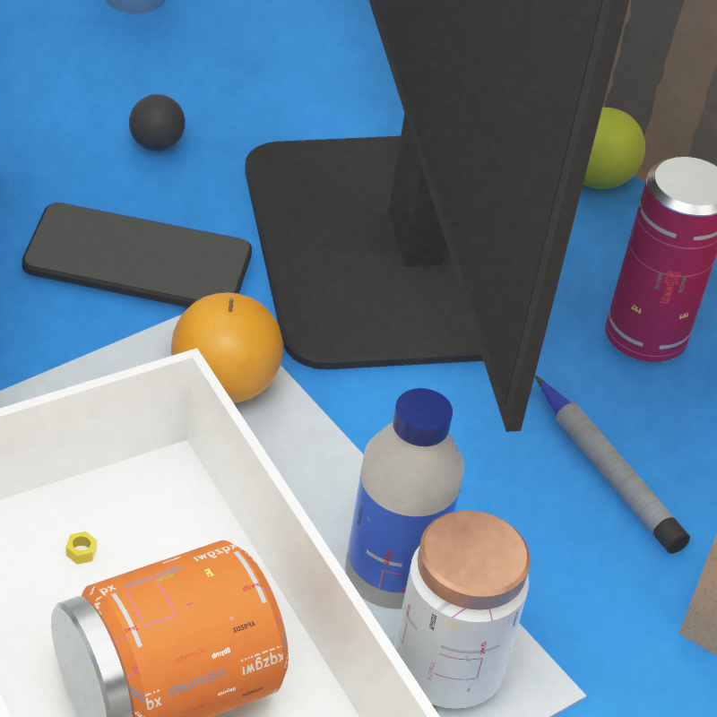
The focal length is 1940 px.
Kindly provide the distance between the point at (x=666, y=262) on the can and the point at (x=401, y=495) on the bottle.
26.9 centimeters
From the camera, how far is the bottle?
103.3 centimeters
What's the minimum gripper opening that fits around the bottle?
5.3 centimeters
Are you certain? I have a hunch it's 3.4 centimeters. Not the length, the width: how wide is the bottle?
5.3 centimeters
